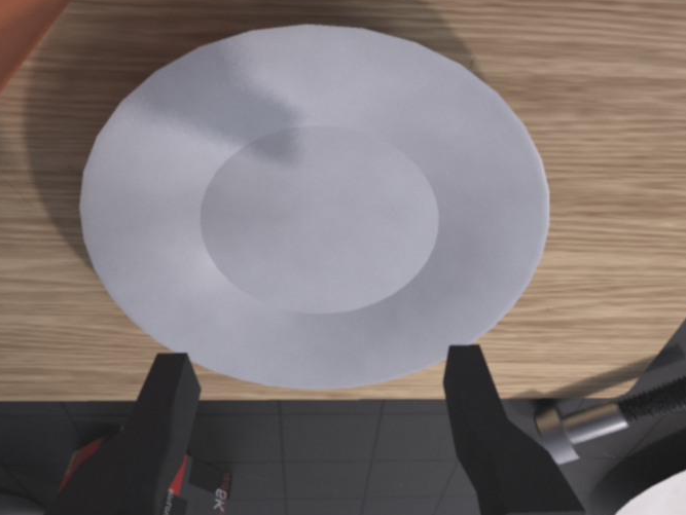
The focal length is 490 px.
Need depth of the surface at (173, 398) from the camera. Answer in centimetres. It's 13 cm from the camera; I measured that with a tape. 13 cm
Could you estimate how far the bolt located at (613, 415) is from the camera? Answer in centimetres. 26.3 cm
